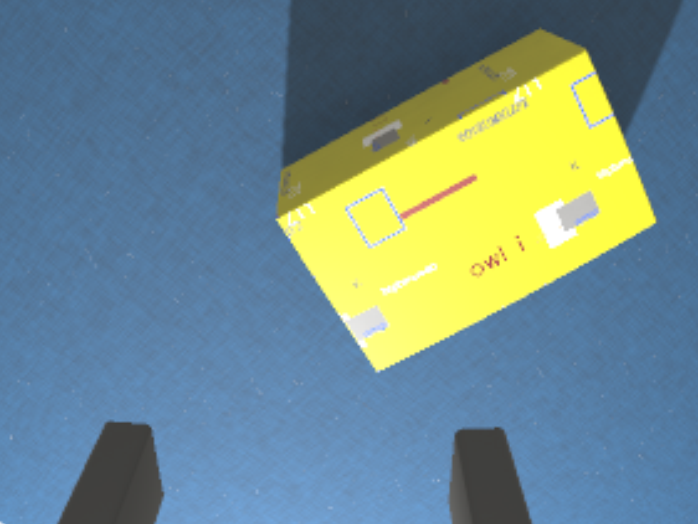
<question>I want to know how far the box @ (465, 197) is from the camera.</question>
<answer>38.8cm, roughly.</answer>
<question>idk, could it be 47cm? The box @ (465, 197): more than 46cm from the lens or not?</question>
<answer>No</answer>
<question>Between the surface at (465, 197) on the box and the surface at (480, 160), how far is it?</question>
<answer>The distance is about 2.2cm.</answer>
